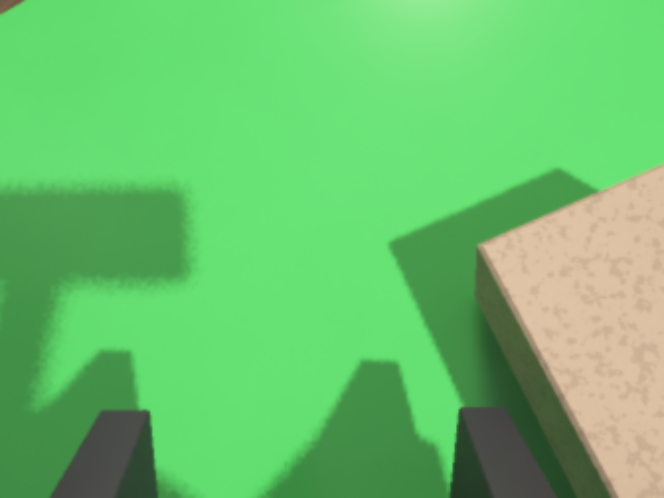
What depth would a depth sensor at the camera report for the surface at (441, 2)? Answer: 0.174 meters.
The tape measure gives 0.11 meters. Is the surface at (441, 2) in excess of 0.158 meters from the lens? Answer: No.
